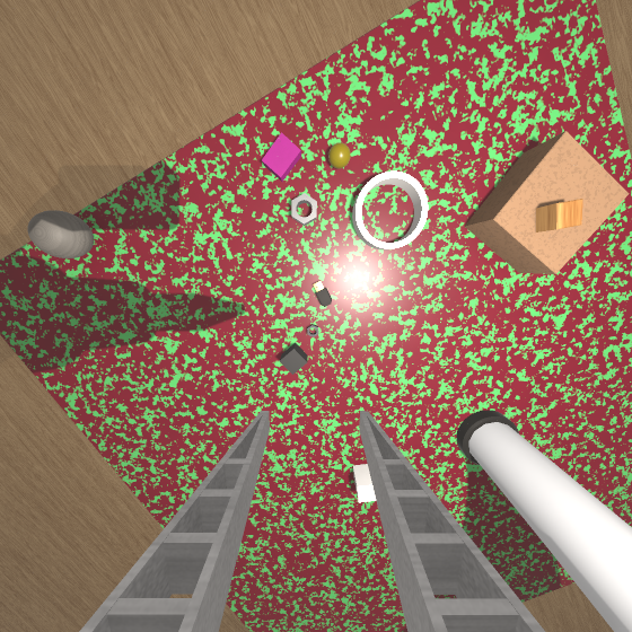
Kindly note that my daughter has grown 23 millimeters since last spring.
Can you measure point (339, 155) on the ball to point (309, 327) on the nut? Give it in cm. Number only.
22
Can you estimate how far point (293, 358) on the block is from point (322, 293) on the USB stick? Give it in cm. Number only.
9.8
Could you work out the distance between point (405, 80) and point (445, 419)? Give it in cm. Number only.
47.6
